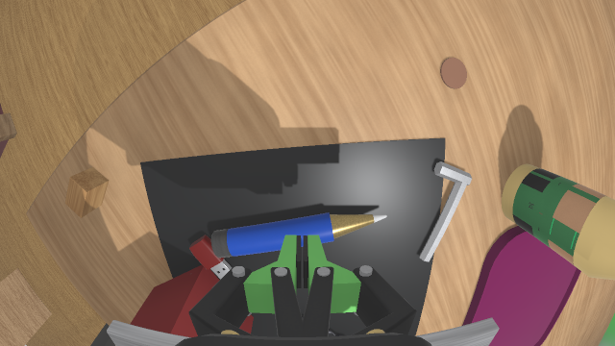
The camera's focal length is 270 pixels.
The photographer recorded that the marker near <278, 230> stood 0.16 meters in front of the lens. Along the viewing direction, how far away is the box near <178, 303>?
That's 0.142 meters.
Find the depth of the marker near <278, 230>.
The camera is 0.16 meters from the marker near <278, 230>.
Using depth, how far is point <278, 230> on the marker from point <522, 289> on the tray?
0.281 meters
